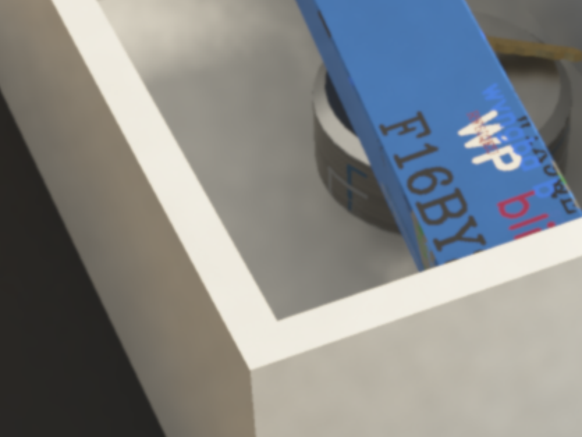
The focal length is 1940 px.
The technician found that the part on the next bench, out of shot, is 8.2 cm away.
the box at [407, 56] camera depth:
57.1 cm
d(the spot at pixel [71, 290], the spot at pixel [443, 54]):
14.7 cm
